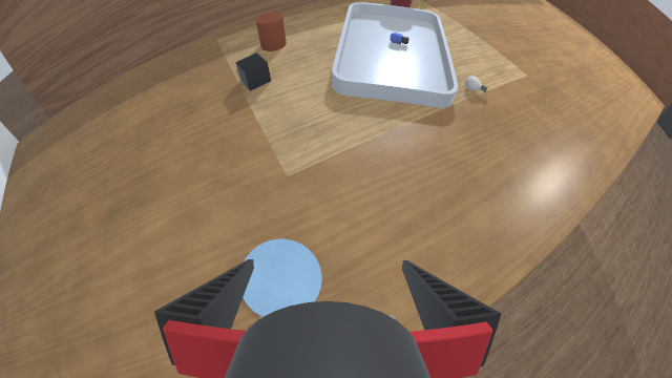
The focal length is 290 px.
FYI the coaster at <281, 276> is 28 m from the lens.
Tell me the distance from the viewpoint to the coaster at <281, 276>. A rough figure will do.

That 28 m doesn't fit this picture. I'd estimate 0.3 m.

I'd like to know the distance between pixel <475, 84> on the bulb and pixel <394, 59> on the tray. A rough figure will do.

about 0.15 m

